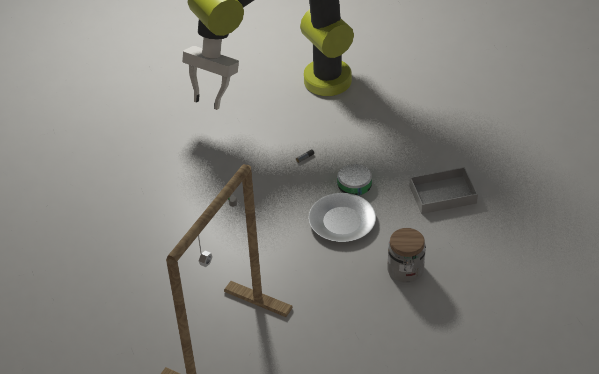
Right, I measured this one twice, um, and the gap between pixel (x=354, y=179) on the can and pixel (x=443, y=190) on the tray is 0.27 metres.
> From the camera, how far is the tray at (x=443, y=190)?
The tray at (x=443, y=190) has a depth from the camera of 3.26 metres.
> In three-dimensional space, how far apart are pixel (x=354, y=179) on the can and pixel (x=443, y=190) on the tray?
As the crow flies, pixel (x=354, y=179) on the can to pixel (x=443, y=190) on the tray is 0.27 metres.
